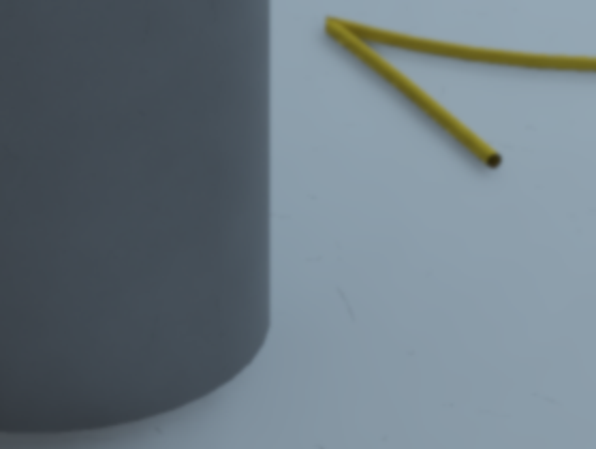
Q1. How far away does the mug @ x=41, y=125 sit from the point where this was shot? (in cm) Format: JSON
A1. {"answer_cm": 35.7}

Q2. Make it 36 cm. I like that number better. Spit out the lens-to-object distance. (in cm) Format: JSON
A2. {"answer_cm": 35.7}

